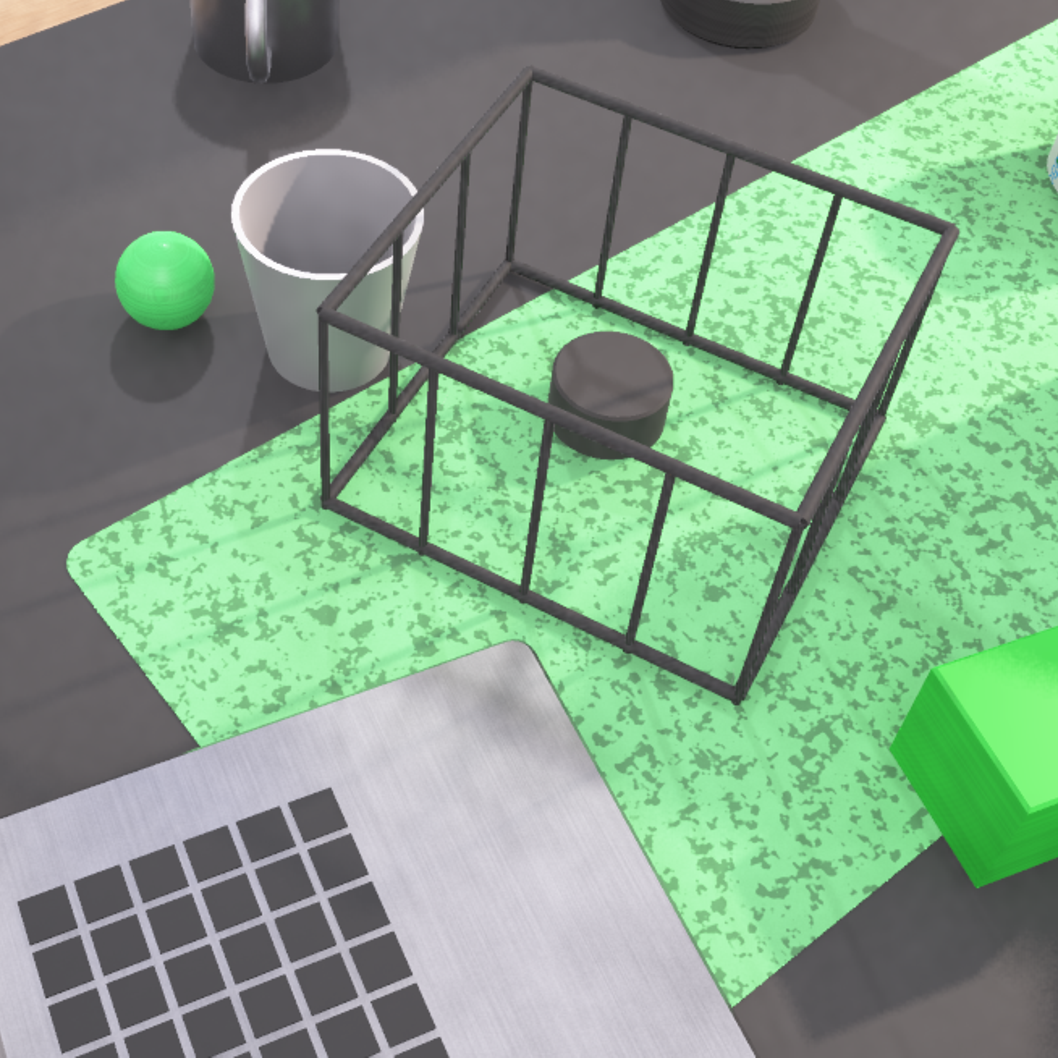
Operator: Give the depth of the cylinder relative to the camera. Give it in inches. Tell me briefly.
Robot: The depth is 26.5 inches.
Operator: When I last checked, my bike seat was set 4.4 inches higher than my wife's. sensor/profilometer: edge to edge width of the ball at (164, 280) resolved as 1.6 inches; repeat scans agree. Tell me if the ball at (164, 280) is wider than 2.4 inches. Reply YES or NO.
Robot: NO
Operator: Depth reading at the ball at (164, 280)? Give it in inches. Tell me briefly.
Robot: That's 26.5 inches.
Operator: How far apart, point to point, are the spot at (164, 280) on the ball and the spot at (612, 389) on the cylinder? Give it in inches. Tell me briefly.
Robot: I get 7.5 inches.
